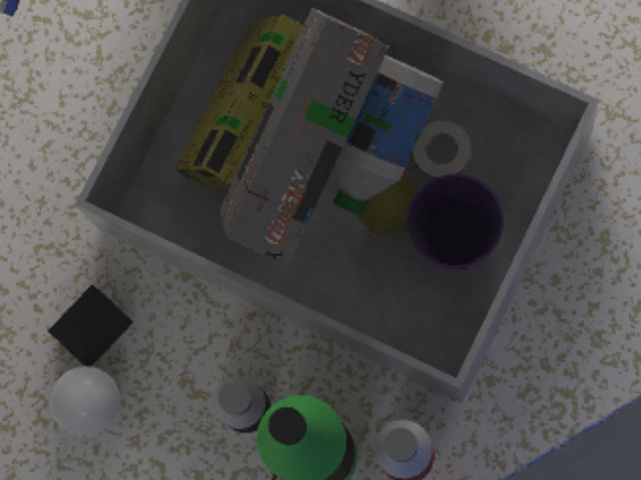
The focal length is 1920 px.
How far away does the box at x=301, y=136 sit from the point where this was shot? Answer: about 167 cm
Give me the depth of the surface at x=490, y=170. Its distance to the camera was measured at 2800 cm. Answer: Roughly 190 cm. The 2800 cm figure must have the wrong number or unit.
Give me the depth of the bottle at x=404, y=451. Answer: about 172 cm
